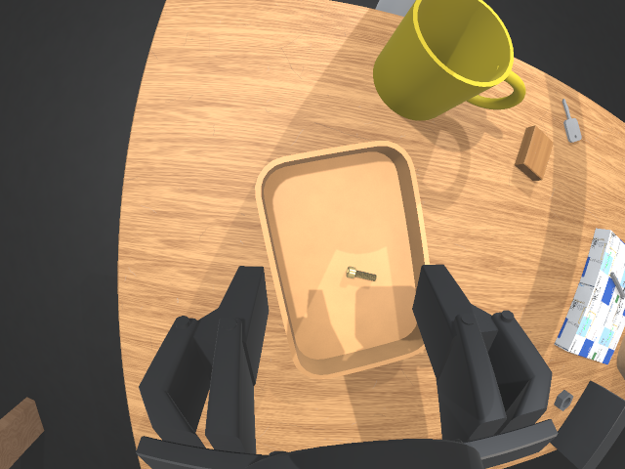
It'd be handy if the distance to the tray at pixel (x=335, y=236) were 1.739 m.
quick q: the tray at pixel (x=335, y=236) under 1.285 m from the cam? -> yep
